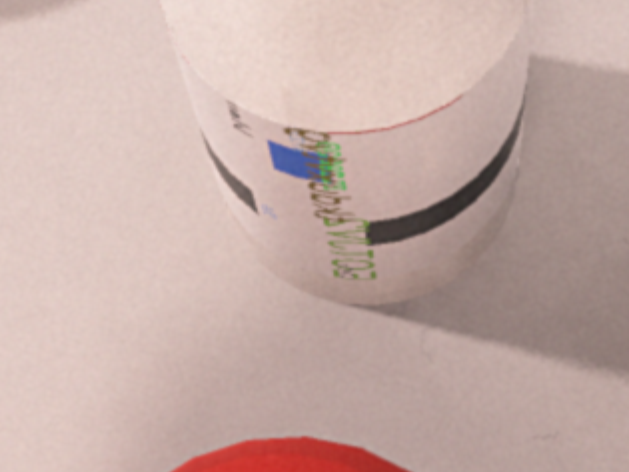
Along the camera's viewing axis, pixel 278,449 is 28.1 cm out.
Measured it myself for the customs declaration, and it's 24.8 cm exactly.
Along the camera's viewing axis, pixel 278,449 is 24.8 cm out.
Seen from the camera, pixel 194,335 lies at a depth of 30 cm.
